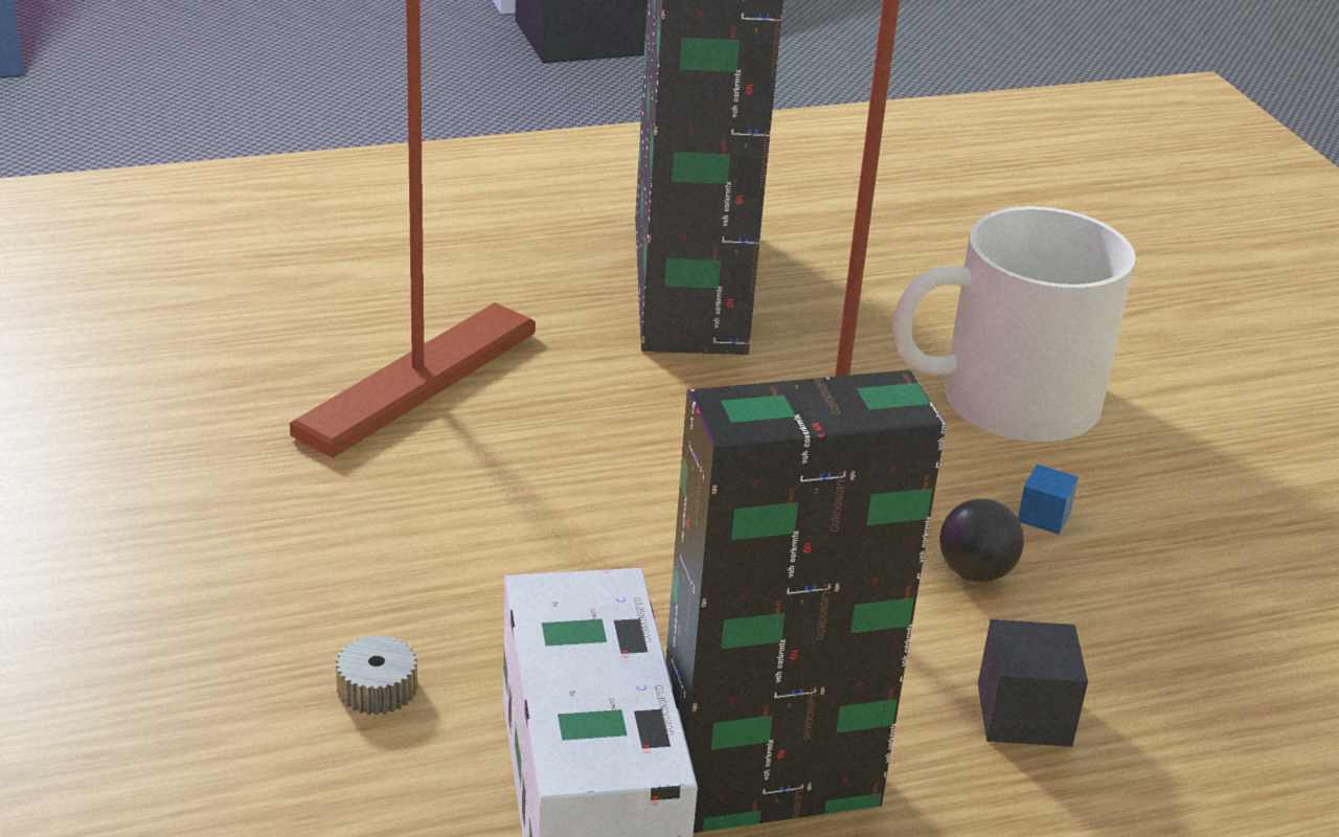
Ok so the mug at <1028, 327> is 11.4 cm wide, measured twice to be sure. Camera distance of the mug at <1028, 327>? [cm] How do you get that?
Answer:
Actual span ≈ 11.4 cm (from the question)
Edges: (902, 294), (1116, 341)
Span in the image = √((1116 − 902)² + (341 − 294)²) = 219 px
Focal length ≈ 1960 px
Distance from the camera = focal length × actual span / span in the image = 1960 × 11.4 / 219 = 102.0 cm
